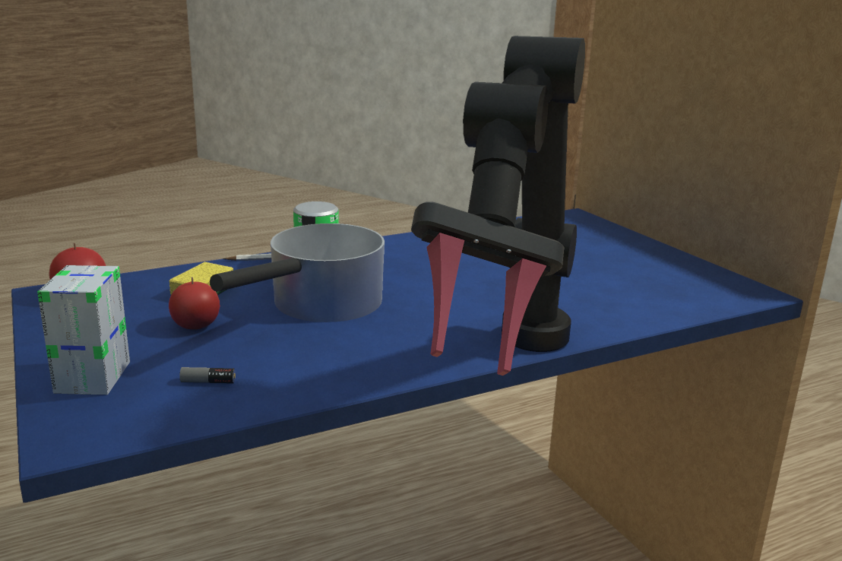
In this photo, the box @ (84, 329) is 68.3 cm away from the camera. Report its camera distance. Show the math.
Distance ≈ 68.3 cm, as given
No estimate is needed, so the answer is 68.3 cm.
